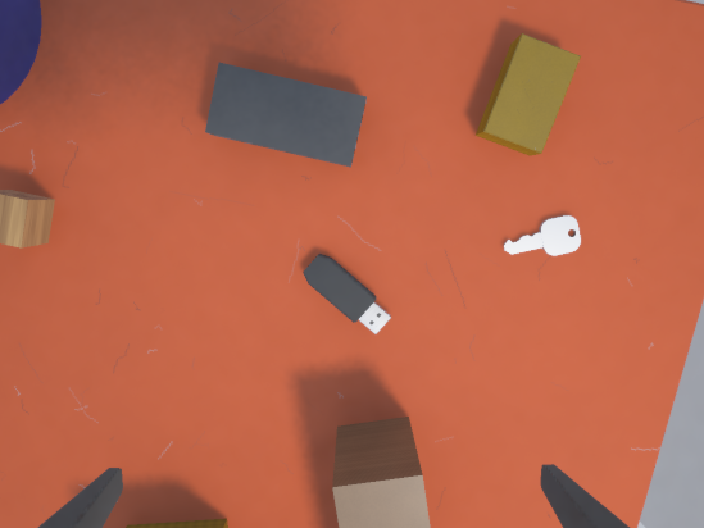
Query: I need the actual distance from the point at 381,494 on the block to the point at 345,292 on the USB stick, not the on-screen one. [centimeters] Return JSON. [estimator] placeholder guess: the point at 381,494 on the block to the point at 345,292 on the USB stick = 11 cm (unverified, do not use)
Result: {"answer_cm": 9.3}
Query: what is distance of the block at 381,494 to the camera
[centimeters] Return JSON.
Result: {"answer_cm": 23.1}
